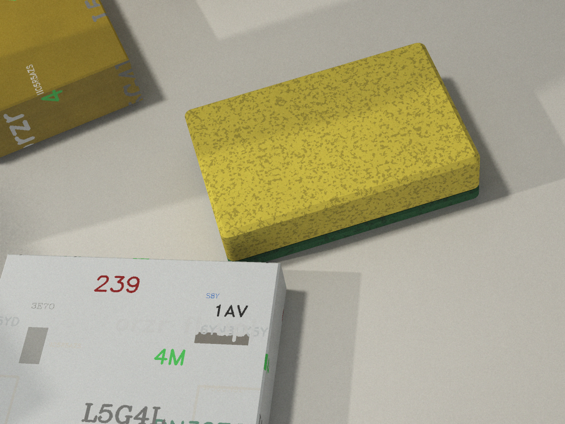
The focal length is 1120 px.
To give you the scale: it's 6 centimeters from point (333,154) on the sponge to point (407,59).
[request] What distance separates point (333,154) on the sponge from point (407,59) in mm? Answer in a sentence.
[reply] The straight-line distance between point (333,154) on the sponge and point (407,59) is 60 mm.
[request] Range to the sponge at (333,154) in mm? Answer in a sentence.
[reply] The camera sees the sponge at (333,154) at a depth of 465 mm.
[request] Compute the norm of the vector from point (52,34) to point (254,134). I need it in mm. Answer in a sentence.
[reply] In the real scene, point (52,34) and point (254,134) are separated by 116 mm, point to point.
